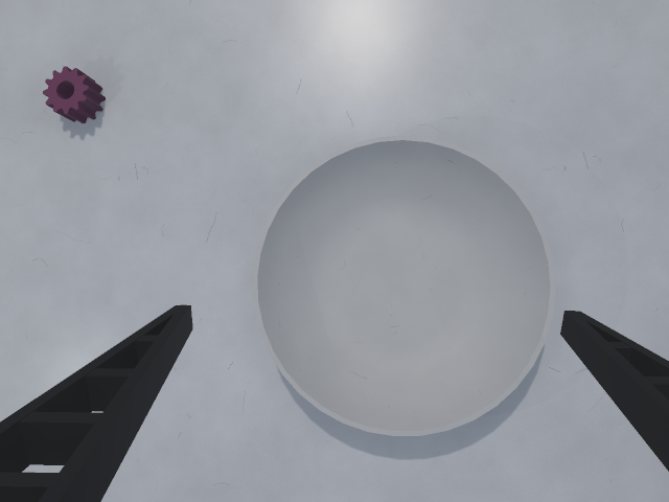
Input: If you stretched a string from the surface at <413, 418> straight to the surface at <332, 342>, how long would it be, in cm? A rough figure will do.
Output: 7
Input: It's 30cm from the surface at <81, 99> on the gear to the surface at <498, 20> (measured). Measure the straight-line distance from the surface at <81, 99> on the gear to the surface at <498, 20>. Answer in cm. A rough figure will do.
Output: 30
